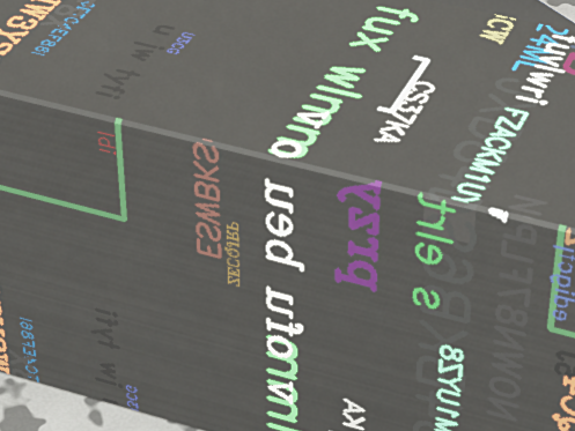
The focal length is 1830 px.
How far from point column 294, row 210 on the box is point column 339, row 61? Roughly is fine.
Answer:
around 4 centimetres
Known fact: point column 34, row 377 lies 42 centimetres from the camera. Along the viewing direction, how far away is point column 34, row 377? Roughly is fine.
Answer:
42 centimetres
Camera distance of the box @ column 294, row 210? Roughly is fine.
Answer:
around 36 centimetres
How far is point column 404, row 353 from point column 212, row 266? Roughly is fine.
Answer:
around 4 centimetres
